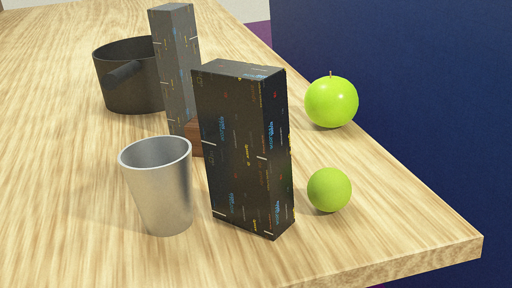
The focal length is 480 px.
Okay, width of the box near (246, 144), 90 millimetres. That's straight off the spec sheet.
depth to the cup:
459 millimetres.
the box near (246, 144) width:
90 millimetres.
